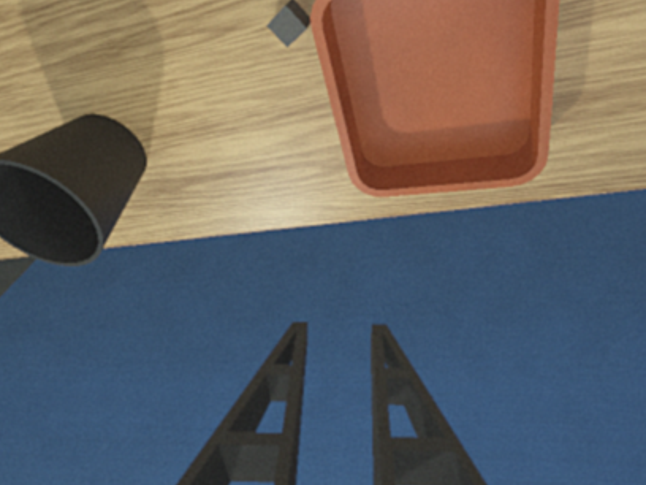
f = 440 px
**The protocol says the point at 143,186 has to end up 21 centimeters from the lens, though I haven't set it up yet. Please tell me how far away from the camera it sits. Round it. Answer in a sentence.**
Measured from the camera, the point at 143,186 is 38 centimeters away.

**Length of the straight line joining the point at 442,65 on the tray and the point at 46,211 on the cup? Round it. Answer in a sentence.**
A string stretched from the point at 442,65 on the tray to the point at 46,211 on the cup would measure 31 centimeters.

